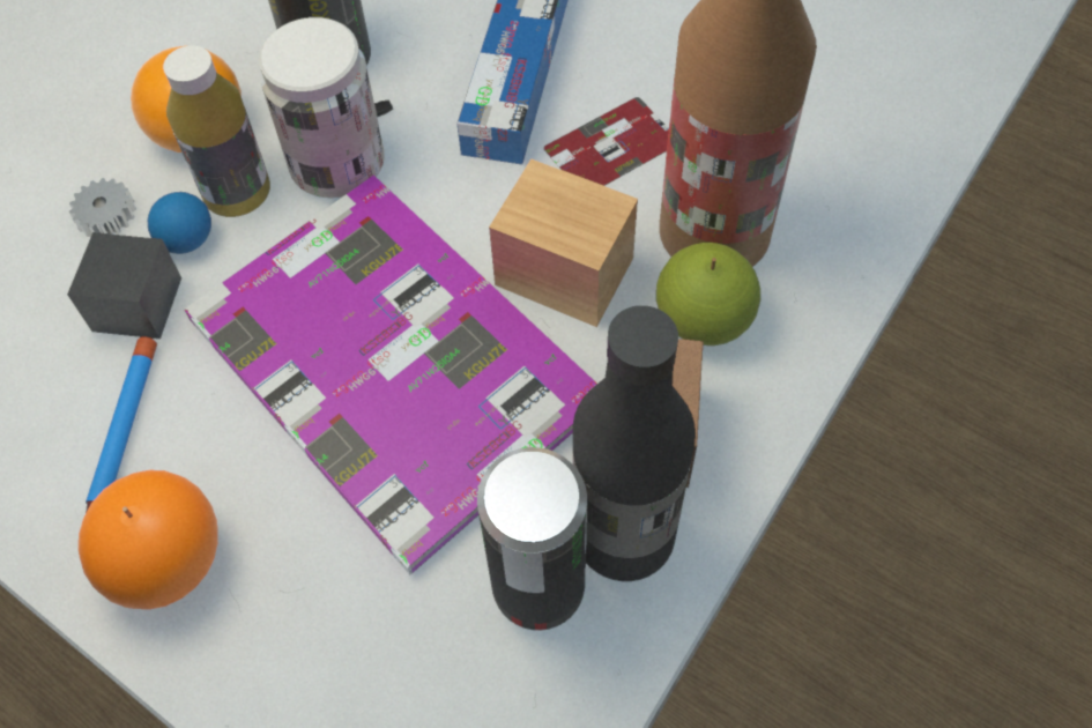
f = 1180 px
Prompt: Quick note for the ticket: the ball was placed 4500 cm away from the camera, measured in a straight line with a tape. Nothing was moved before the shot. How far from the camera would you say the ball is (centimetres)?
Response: About 79.1 cm, going by the photo. Is 4500 cm a typo?

